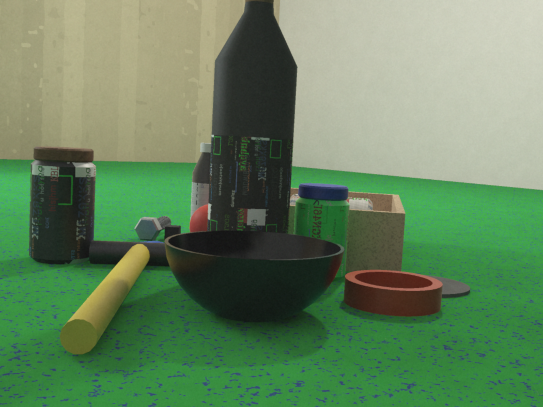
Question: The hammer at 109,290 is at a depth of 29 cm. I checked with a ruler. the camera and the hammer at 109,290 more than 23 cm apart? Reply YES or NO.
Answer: YES.

